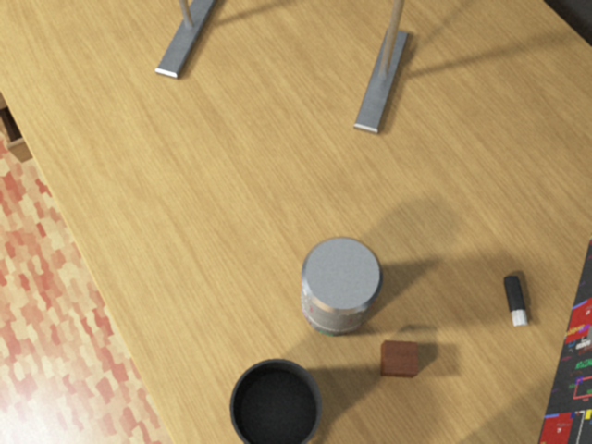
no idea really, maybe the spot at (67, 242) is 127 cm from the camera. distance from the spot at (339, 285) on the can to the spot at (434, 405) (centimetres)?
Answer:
around 17.6 centimeters
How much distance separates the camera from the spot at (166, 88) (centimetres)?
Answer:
around 69.6 centimeters
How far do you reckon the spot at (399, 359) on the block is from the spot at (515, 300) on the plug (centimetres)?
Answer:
around 14.6 centimeters
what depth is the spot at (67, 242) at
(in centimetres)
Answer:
around 134.9 centimeters
